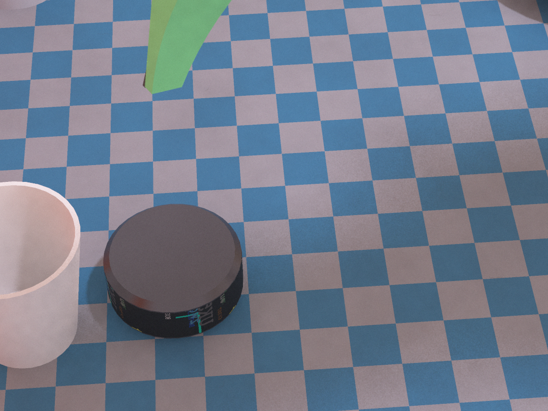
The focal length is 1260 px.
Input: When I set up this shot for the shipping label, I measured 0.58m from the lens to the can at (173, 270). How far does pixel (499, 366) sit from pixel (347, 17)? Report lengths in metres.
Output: It comes to 0.248m.
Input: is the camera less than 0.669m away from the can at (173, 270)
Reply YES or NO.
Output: YES
